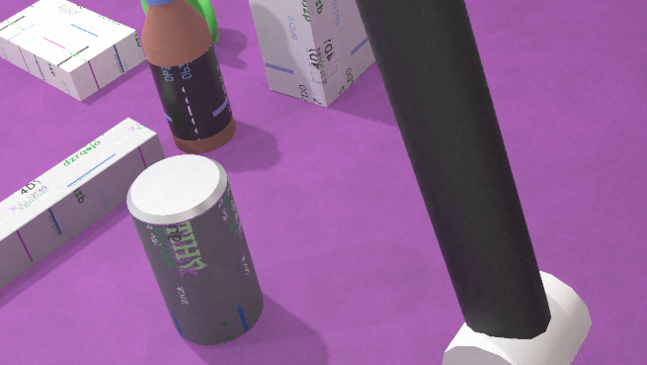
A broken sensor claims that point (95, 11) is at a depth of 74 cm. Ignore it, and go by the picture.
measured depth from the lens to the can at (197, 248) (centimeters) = 57.5
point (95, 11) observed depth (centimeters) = 104.9
